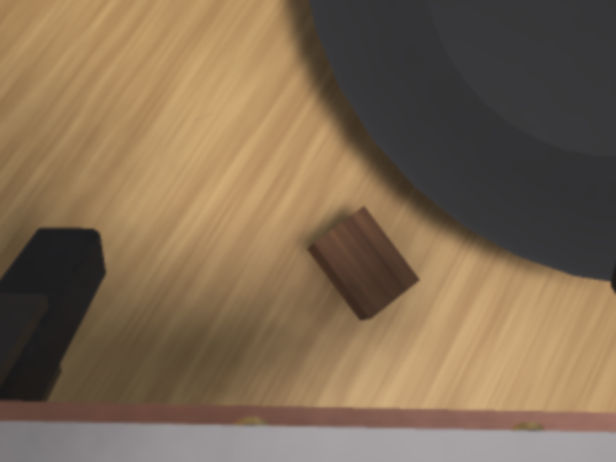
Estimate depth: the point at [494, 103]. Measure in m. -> Its depth is about 0.272 meters.
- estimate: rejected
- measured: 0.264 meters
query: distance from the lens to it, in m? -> 0.264 meters, as you mentioned.
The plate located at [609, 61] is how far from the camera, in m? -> 0.274 meters.
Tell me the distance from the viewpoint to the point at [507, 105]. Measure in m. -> 0.265 meters.
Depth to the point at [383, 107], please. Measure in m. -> The depth is 0.24 meters.
